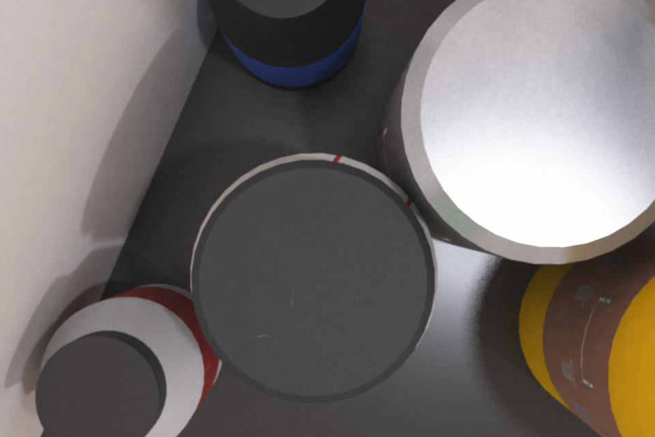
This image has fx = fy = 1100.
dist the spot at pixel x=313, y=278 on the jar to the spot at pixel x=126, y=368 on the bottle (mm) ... 53
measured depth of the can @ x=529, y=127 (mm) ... 239
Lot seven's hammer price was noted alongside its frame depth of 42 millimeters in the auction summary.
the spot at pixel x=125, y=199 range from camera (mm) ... 331
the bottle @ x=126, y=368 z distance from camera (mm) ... 266
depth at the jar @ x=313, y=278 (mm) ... 250
